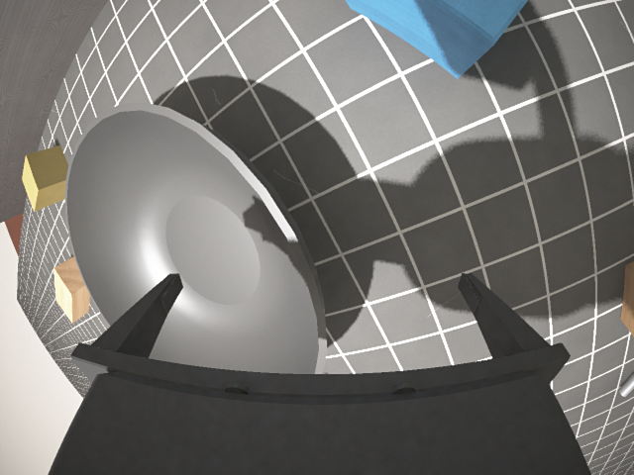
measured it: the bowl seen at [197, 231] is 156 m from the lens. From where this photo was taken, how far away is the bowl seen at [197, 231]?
It looks closer to 156 mm, so I'd double-check that 156 m.
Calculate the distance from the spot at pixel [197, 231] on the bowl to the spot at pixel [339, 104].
104 mm
